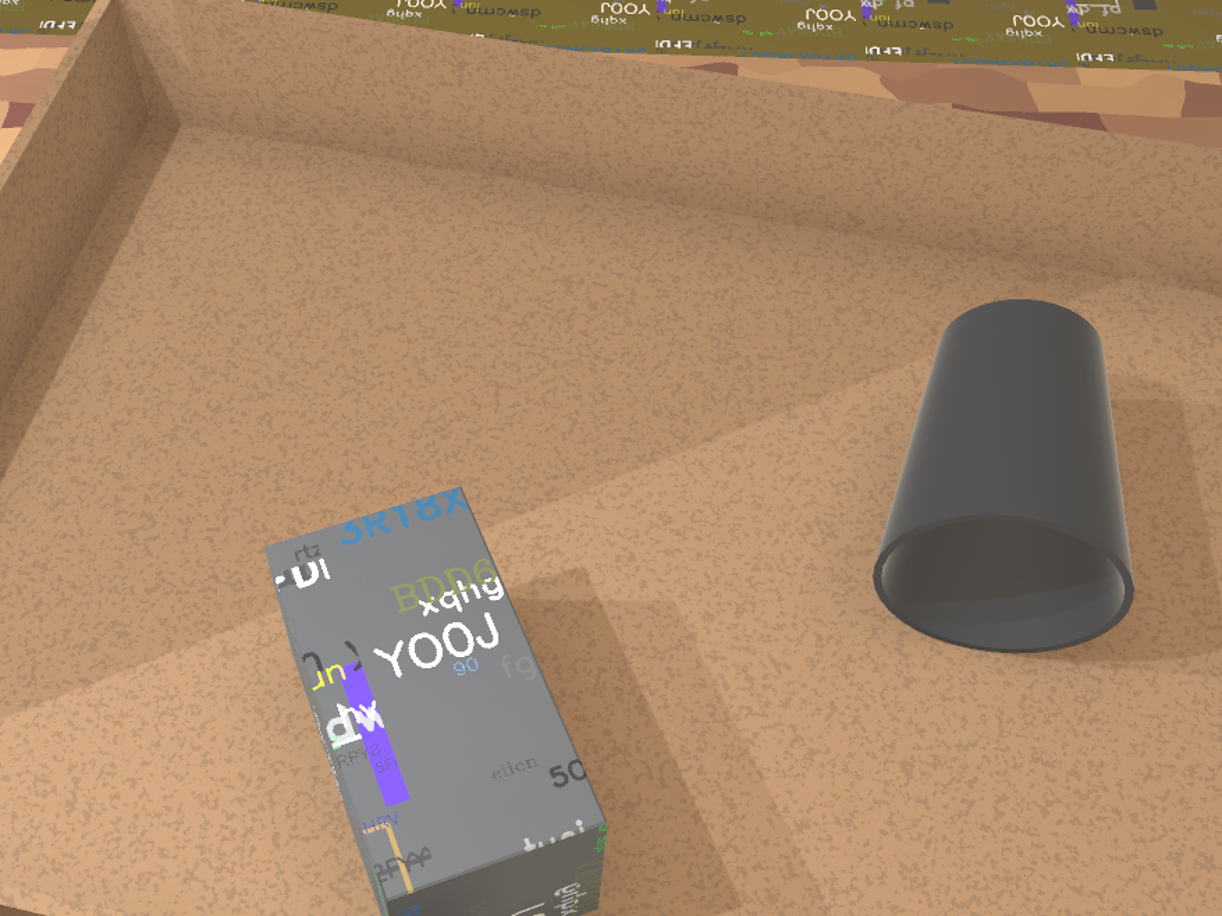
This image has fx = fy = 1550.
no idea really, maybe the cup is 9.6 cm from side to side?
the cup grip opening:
7.5 cm
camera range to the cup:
51.9 cm
